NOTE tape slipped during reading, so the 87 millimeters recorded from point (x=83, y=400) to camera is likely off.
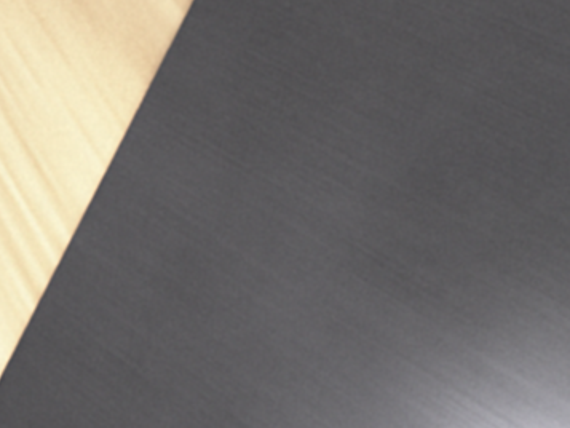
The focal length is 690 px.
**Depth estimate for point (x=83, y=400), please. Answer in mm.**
207 millimeters

